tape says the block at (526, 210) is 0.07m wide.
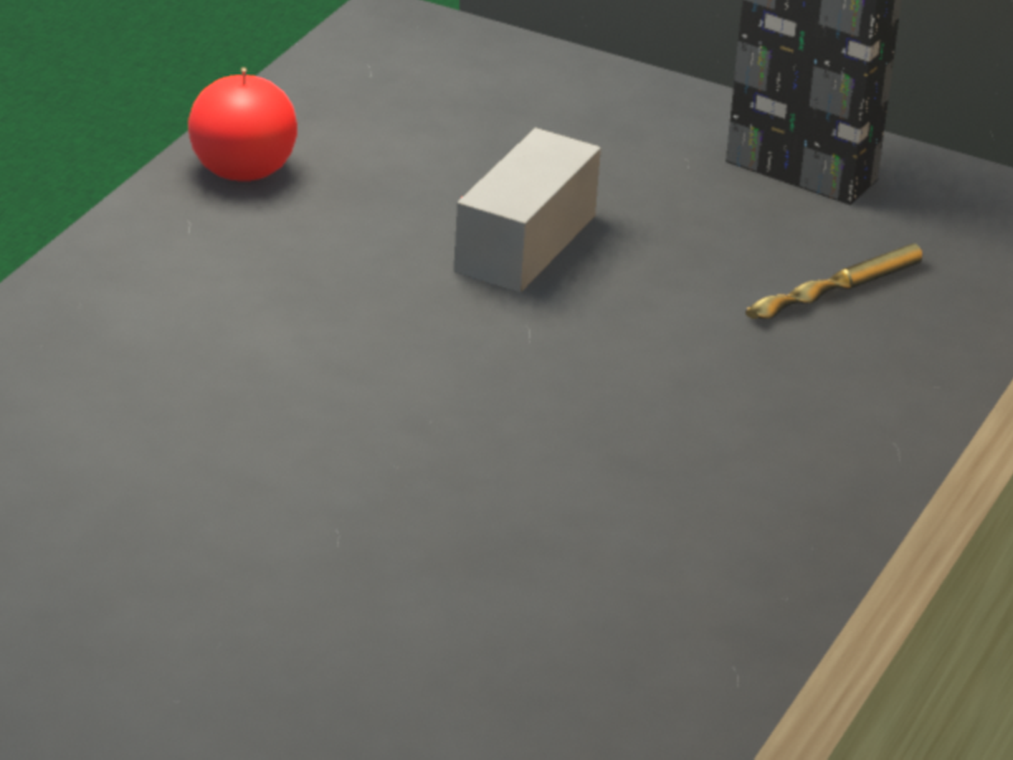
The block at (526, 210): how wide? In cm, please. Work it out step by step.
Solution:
Physical size = 7.0 cm (as stated)
Answer: 7.0 cm
